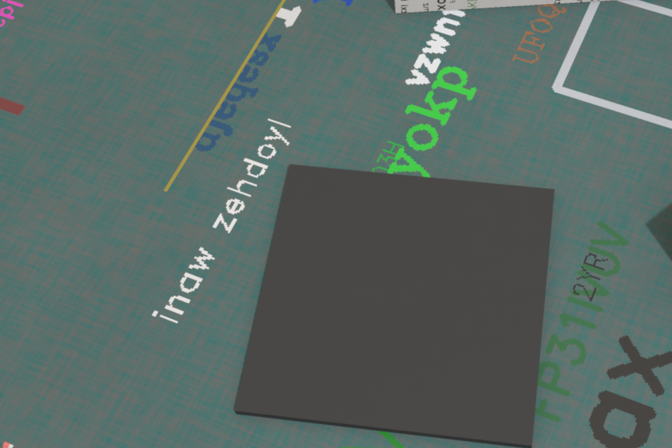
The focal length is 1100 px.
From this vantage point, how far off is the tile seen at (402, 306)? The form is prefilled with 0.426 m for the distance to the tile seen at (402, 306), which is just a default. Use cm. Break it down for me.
Real size ≈ 9.5 cm
Edge pixels: (262, 287), (542, 319)
Size in the image = √((542 - 262)² + (319 - 287)²) = 282 px
Distance = focal length · real size / size in the image = 1100 · 9.5 / 282 = 37.1 cm
